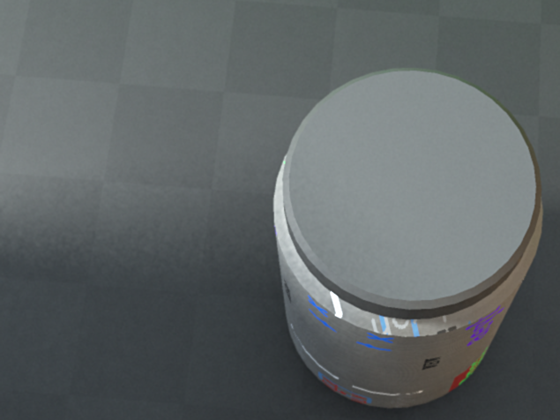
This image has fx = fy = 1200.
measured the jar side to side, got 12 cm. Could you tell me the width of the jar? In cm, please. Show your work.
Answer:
Real size = 12.0 cm, as given
There's nothing to calculate: the width is 12.0 cm.
